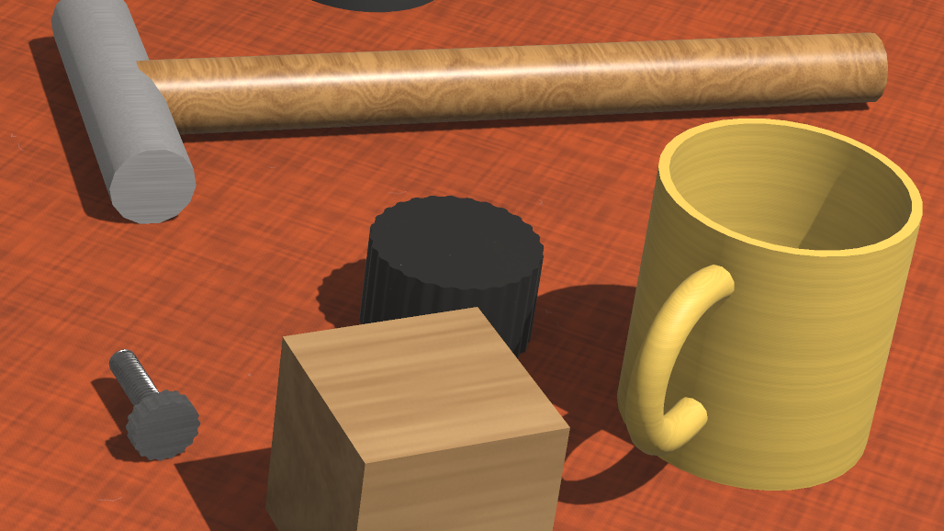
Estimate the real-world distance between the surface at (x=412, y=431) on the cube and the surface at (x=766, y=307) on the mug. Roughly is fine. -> 11 centimetres
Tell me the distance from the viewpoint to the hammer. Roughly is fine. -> 86 centimetres
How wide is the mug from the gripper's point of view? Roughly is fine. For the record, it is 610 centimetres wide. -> It looks closer to 7 centimetres, so I'd double-check that 610 centimetres.
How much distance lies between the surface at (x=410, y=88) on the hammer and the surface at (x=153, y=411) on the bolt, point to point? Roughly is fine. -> 20 centimetres
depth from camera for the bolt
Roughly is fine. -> 69 centimetres
